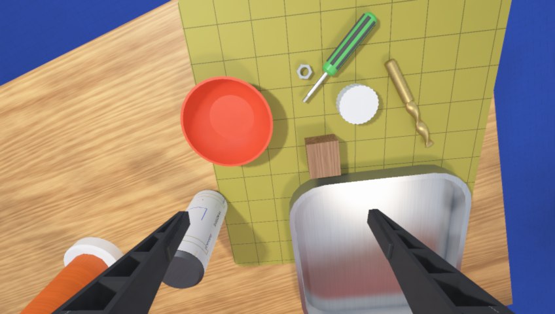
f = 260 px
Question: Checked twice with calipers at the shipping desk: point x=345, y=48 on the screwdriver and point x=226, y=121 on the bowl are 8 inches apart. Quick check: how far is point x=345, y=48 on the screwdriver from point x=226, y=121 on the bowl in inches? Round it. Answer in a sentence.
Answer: The stated value is 8 inches.

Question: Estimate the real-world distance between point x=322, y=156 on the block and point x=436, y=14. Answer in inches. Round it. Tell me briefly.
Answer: 10 inches

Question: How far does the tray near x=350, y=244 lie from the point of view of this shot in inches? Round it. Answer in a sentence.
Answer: The camera is 20 inches from the tray near x=350, y=244.

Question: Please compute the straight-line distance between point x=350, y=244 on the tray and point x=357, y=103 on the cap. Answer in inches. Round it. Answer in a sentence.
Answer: I get 11 inches.

